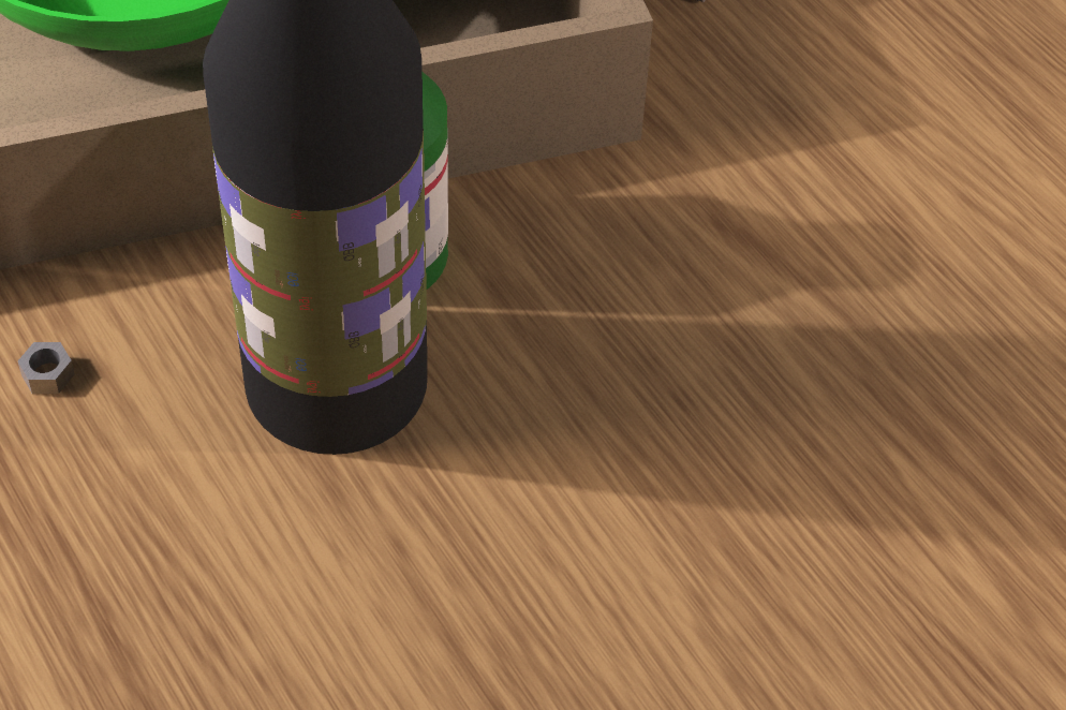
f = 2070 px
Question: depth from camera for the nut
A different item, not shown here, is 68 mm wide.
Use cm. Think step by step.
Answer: True size ≈ 2.2 cm
Edge pixels: (19, 367), (72, 367)
Size in pixels = 72 - 19 = 53 px
Distance = focal length * true size / size in pixels = 2070 * 2.2 / 53 = 85.9 cm
